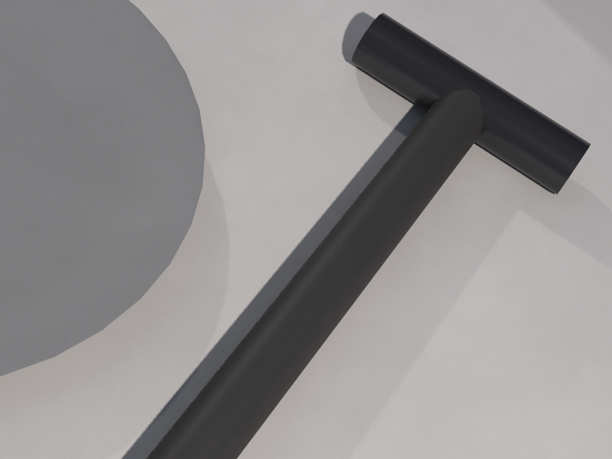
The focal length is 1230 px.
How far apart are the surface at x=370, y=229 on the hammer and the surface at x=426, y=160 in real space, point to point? Approximately 2 inches
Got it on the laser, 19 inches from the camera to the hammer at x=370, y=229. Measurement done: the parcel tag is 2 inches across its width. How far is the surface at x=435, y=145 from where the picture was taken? Approximately 20 inches
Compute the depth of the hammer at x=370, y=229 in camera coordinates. 19 inches
